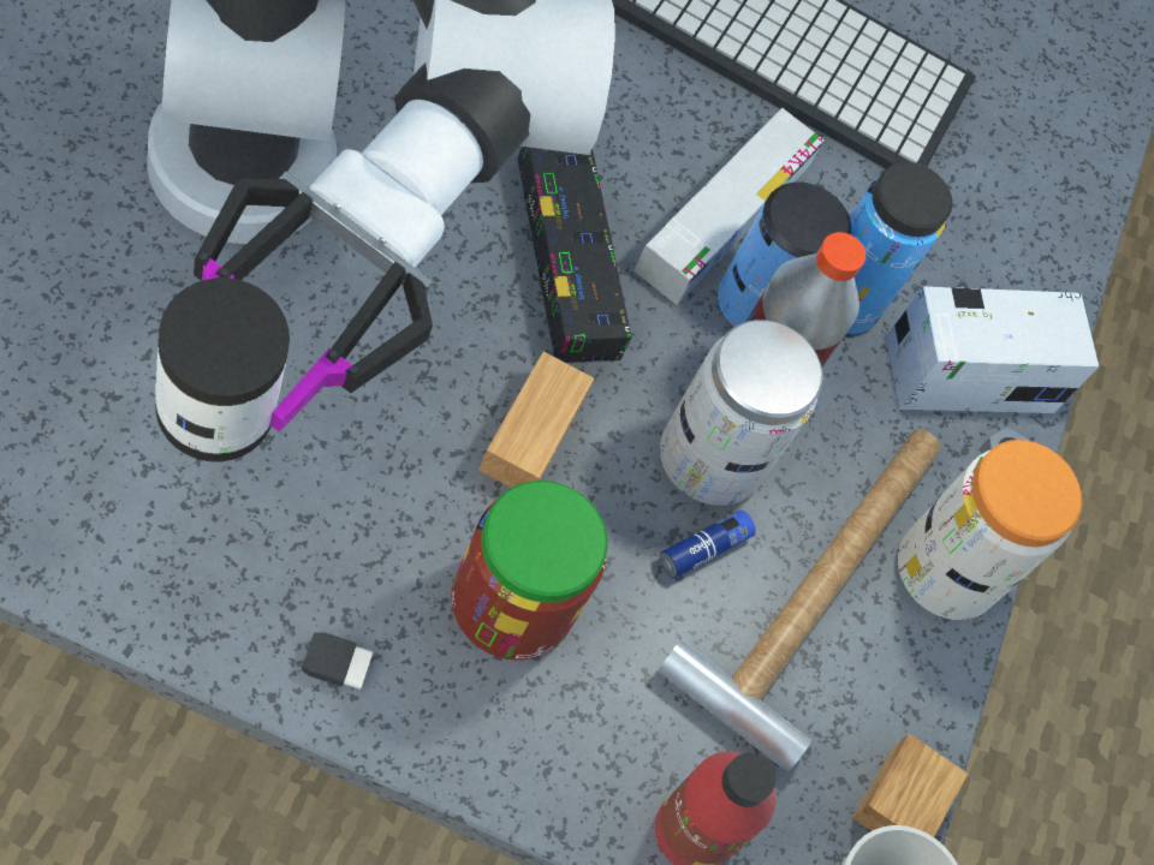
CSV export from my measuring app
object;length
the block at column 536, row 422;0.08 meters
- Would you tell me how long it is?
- 0.08 meters
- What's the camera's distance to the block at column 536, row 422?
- 1.06 meters
